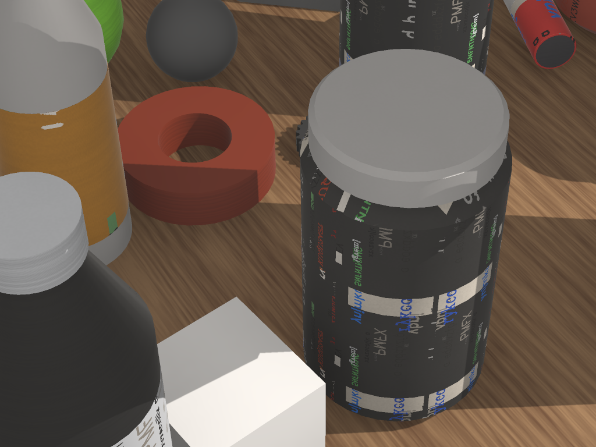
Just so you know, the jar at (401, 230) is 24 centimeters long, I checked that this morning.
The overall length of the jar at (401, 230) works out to 24 centimeters.
